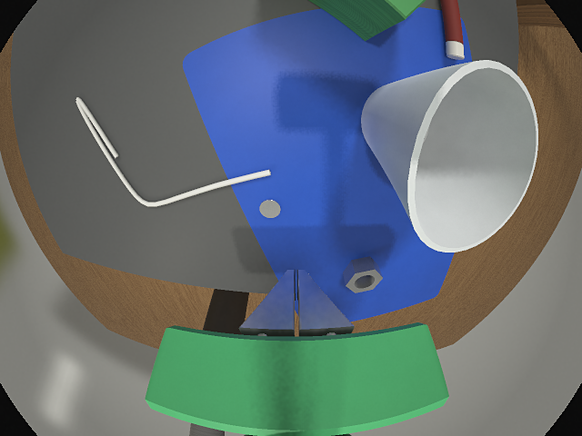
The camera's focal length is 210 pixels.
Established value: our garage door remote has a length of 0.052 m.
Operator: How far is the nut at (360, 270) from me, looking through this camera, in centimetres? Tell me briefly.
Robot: Close to 20.9cm.
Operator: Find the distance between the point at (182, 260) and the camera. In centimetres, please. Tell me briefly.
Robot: About 22.9cm.
